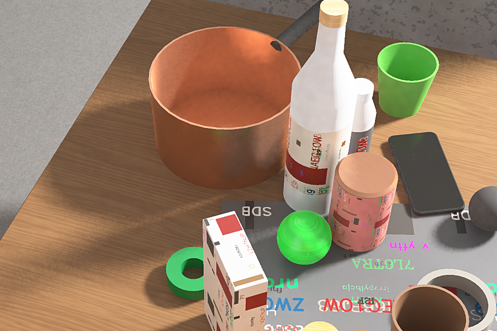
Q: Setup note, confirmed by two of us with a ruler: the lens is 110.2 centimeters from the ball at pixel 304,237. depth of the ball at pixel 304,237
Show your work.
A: Distance = 110.2 cm (from the question)
There's nothing to calculate: the depth is 110.2 cm.
